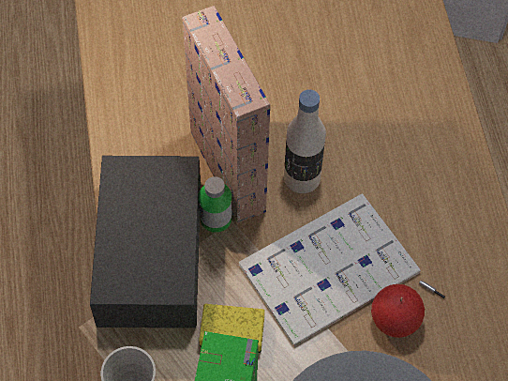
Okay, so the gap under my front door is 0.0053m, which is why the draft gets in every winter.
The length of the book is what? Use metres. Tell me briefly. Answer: Roughly 0.2m at its longest.
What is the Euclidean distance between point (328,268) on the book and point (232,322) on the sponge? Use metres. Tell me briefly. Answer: Roughly 0.2m.
